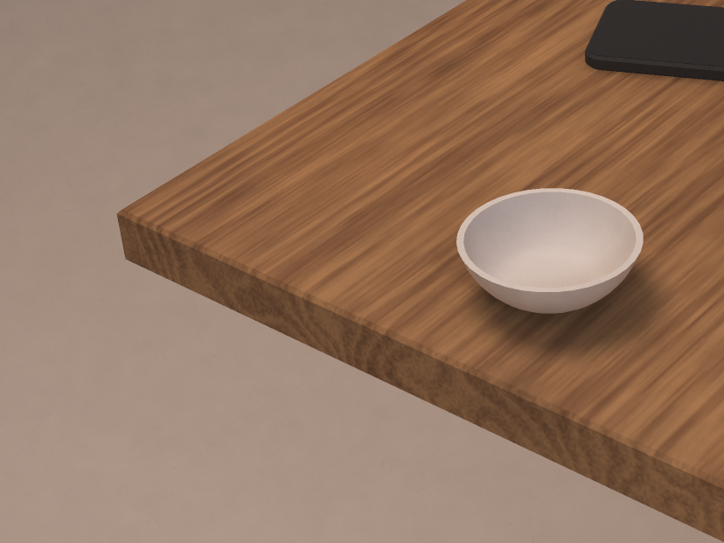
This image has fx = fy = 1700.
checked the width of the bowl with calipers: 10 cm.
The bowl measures 10 cm across.
